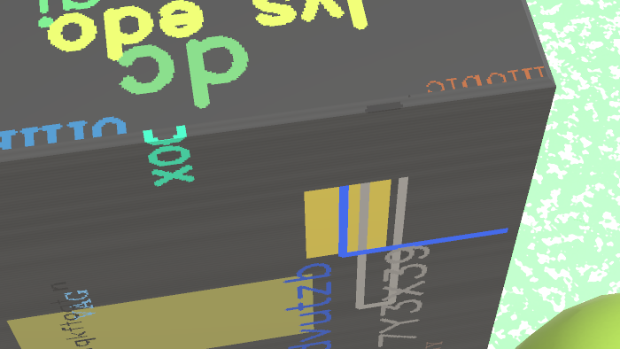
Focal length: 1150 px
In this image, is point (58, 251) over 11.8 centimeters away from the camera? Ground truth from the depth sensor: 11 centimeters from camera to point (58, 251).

No.

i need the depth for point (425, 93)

10 centimeters.

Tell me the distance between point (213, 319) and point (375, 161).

It comes to 3.1 centimeters.

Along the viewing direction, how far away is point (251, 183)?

Depth: 10.6 centimeters.

